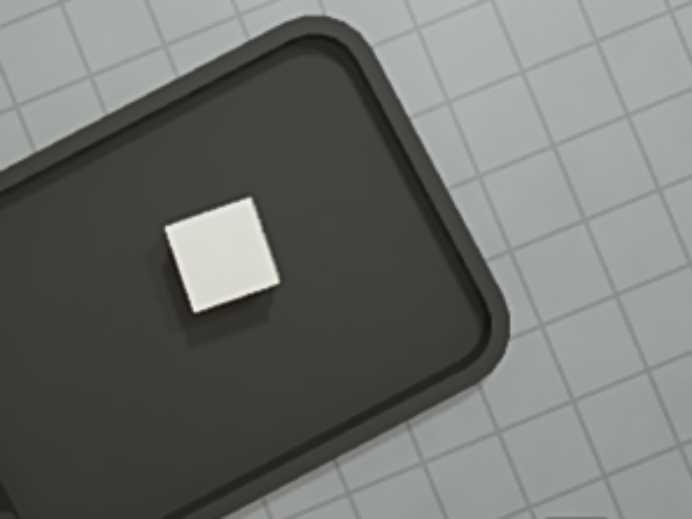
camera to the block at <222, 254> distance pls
Approx. 31.4 cm.
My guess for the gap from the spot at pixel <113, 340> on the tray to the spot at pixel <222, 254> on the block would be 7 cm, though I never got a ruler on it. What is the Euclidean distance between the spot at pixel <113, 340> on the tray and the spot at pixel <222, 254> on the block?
Approx. 7.1 cm.
